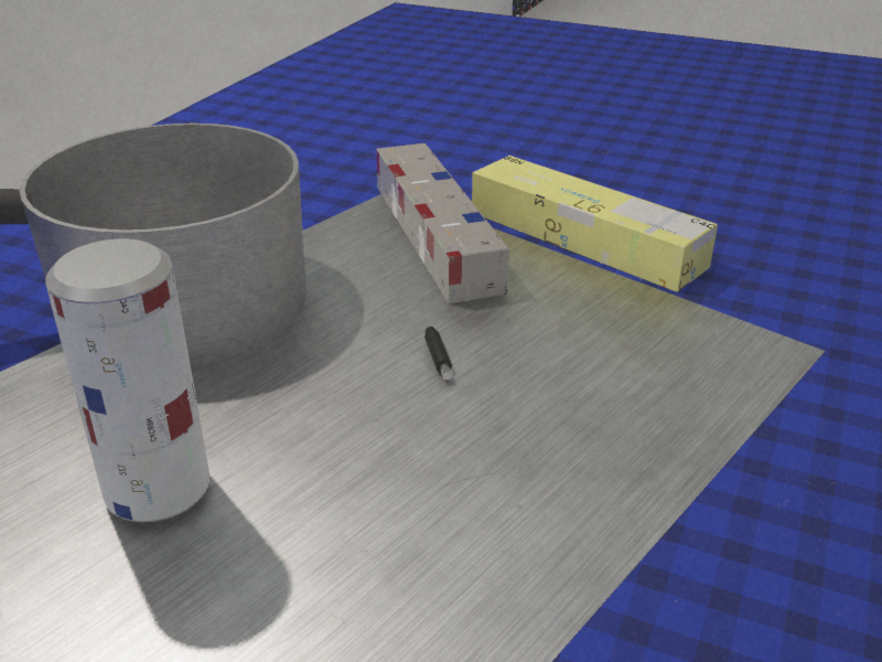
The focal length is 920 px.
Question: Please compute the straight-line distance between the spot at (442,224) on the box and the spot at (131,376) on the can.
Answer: 11.7 in

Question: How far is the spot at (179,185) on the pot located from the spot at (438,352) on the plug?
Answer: 9.8 in

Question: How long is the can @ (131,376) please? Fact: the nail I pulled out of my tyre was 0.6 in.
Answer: 5.4 in

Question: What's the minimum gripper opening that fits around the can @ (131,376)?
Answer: 2 in

